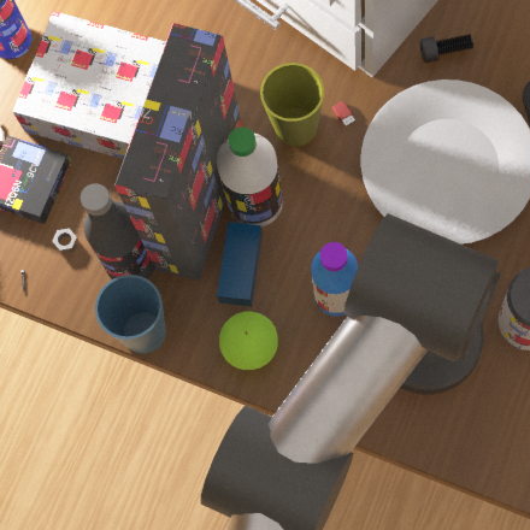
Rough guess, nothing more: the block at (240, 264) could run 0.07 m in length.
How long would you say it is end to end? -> 0.1 m.
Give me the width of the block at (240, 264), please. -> 0.04 m.
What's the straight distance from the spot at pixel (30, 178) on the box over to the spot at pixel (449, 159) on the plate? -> 0.51 m.
